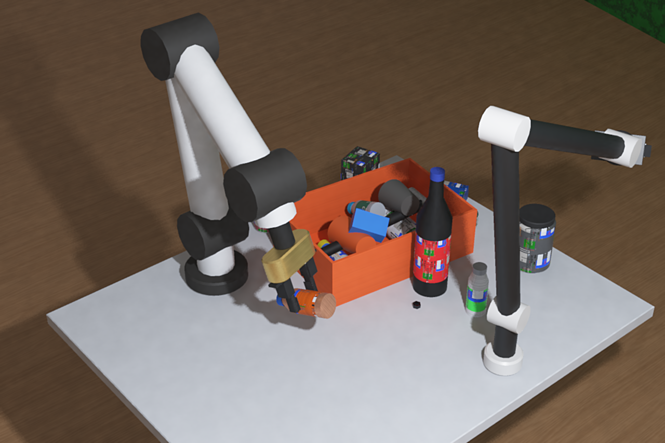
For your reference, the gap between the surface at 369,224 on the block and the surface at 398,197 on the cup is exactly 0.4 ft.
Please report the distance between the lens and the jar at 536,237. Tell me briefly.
The depth is 7.6 ft.
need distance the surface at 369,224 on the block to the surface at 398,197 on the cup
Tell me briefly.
Straight line: 0.4 ft.
